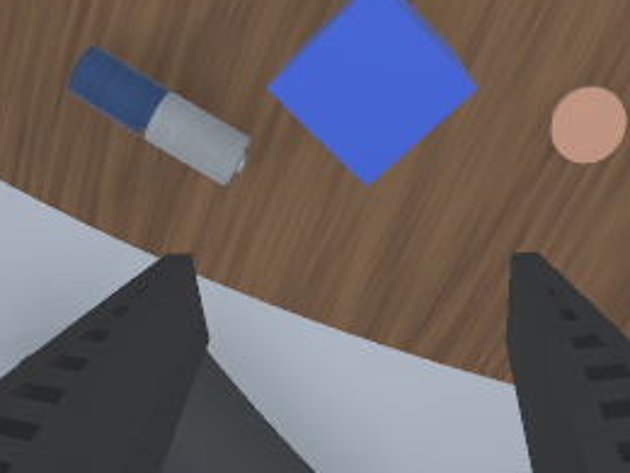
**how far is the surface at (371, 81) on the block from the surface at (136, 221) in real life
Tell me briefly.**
approx 9.5 centimetres

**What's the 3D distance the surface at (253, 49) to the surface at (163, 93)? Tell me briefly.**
Roughly 2.6 centimetres.

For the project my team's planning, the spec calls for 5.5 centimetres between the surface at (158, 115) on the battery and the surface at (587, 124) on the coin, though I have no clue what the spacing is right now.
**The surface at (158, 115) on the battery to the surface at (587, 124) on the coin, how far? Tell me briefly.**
Roughly 11.3 centimetres in a straight line.

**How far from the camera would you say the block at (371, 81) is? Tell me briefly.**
Roughly 11.5 centimetres.

